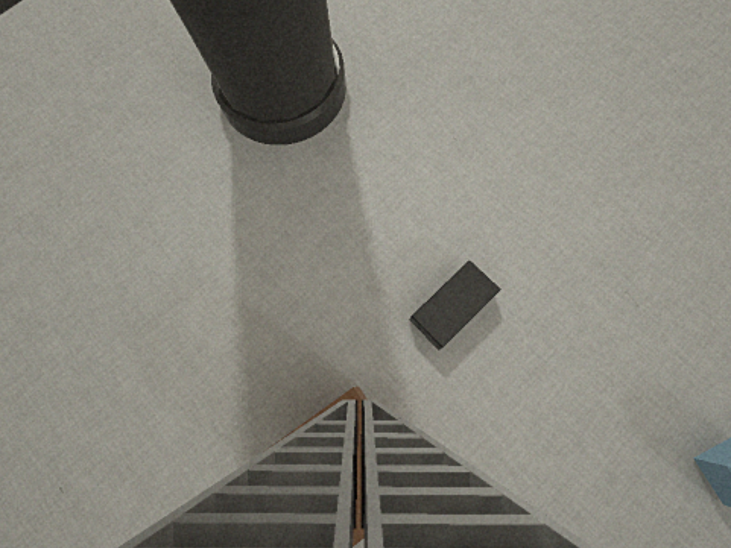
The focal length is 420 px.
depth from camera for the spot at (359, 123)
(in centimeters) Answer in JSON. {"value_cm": 28.5}
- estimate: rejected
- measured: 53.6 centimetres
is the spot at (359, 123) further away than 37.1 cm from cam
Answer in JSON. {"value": true}
